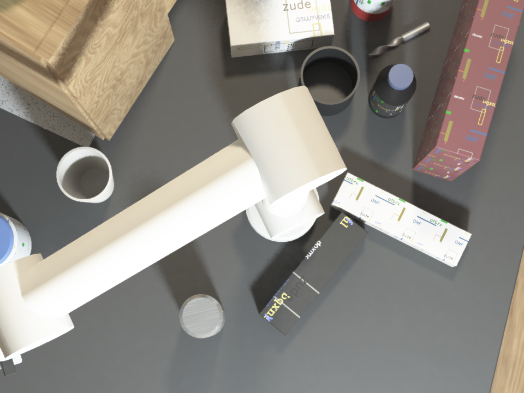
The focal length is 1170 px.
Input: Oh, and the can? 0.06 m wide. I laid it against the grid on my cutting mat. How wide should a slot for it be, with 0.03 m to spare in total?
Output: 0.09 m
